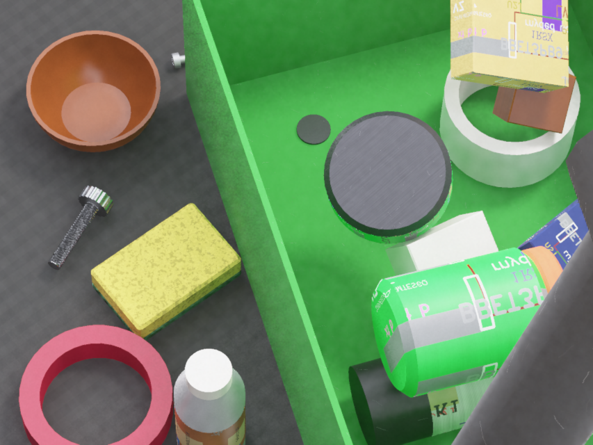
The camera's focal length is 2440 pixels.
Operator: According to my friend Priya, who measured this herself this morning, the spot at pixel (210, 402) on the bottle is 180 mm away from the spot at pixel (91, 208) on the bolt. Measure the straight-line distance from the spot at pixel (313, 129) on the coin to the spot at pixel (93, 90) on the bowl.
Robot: About 134 mm.
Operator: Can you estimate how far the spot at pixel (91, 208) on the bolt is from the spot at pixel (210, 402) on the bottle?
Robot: 180 mm.
